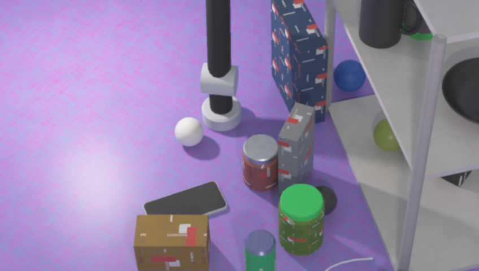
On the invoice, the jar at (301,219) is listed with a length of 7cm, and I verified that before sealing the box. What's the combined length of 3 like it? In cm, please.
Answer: 21cm
